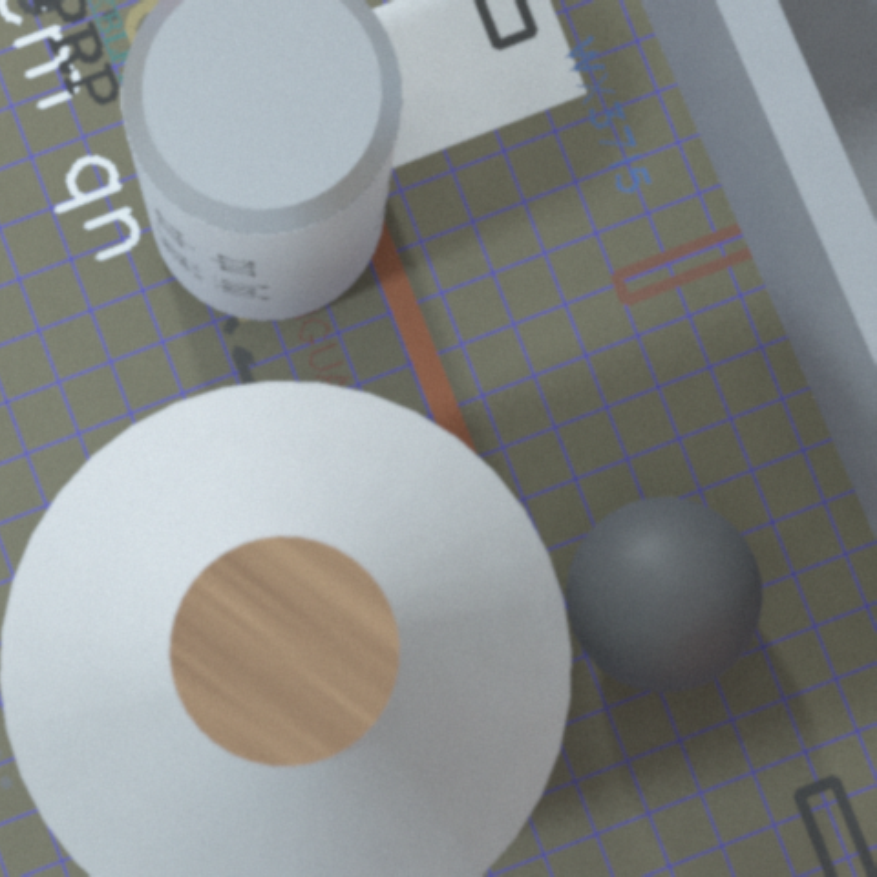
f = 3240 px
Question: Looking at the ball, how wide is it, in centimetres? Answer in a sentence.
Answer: I'd estimate 4.2 cm.

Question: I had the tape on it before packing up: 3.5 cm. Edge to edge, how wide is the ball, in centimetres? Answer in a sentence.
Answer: You said it's 3.5 cm.

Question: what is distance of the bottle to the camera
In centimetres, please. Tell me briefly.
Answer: 35 cm.

